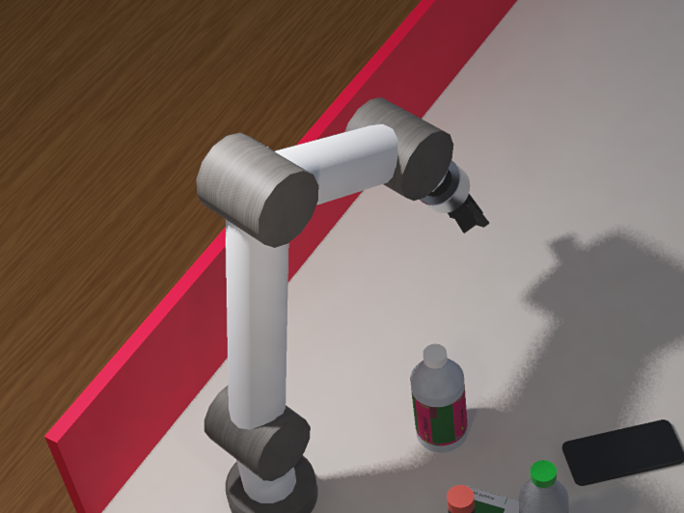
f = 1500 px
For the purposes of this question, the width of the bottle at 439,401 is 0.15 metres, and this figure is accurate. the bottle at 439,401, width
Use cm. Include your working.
True size ≈ 15.0 cm (given)
There's nothing to calculate: the width is 15.0 cm.
